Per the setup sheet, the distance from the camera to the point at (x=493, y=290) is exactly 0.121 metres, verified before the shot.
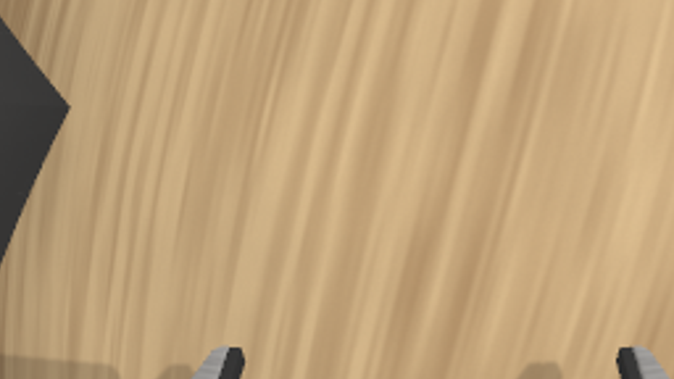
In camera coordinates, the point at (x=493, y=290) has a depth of 0.121 metres.
